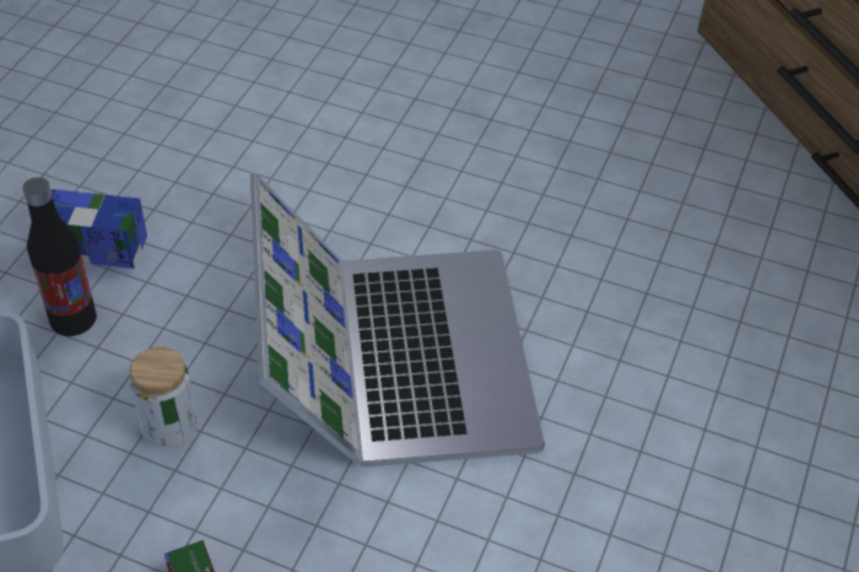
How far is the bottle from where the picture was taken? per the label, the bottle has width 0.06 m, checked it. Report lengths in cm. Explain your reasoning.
True span = 6.0 cm, as given
Edge pixels: (30, 263), (79, 249)
Span in pixels = sqrt((79 - 30)**2 + (263 - 249)**2) = 51 px
Focal length ~ 1260 px
Distance = focal length * true span / span in pixels = 1260 * 6.0 / 51 = 148.2 cm
